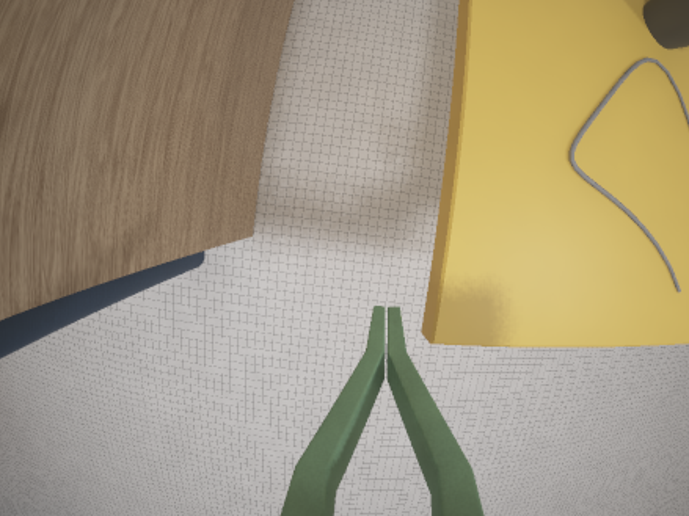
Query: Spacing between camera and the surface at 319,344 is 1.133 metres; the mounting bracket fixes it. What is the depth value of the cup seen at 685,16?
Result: About 0.161 metres
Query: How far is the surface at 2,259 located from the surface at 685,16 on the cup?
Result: About 0.573 metres
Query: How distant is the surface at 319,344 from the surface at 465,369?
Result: About 0.513 metres
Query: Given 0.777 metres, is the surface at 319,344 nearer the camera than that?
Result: No
